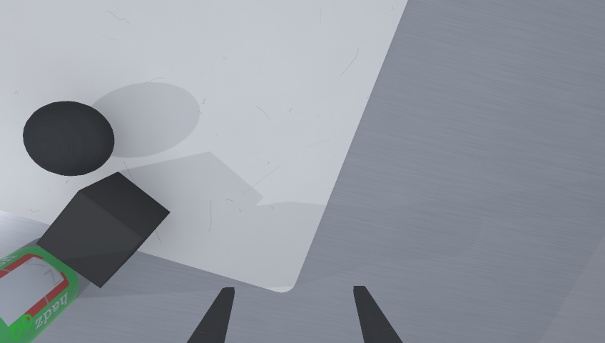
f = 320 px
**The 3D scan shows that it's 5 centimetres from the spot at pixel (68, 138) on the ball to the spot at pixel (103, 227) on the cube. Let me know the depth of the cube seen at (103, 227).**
Approximately 17.7 centimetres.

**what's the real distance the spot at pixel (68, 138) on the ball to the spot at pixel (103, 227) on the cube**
5 centimetres.

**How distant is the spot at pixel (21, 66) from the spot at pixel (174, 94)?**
Approximately 9.1 centimetres.

